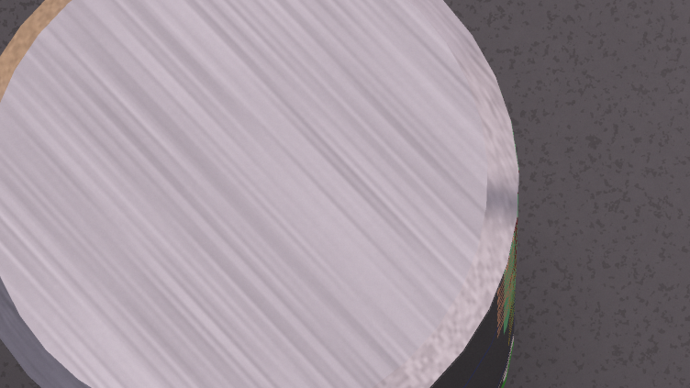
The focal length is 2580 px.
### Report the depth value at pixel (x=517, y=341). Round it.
~44 centimetres

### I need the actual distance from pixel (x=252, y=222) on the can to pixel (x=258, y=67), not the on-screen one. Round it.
~2 centimetres

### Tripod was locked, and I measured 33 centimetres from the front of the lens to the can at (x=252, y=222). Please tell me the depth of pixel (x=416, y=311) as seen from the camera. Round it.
~33 centimetres

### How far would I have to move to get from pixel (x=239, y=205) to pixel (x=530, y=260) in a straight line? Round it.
~12 centimetres

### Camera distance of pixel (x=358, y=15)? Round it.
~34 centimetres

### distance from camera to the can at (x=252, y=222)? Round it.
33 centimetres

